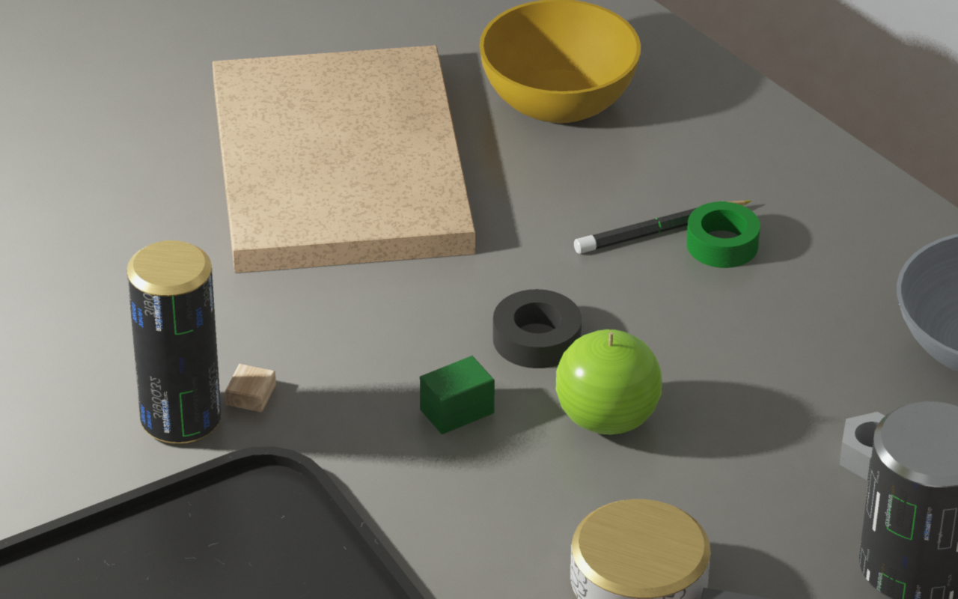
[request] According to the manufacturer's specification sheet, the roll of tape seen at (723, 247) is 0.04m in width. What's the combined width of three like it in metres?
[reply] 0.12m
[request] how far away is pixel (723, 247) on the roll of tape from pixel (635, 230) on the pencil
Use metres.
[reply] 0.05m
